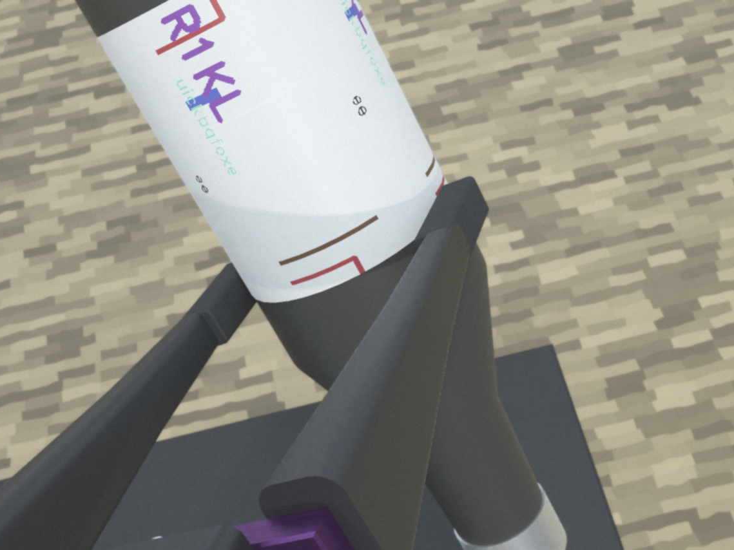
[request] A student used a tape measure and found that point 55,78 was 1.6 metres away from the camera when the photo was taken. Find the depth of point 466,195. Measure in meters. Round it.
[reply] ~0.21 metres
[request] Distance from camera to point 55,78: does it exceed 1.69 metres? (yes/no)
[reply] No
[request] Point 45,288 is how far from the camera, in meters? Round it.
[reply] ~1.4 metres
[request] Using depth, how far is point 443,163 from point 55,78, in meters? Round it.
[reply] ~0.66 metres
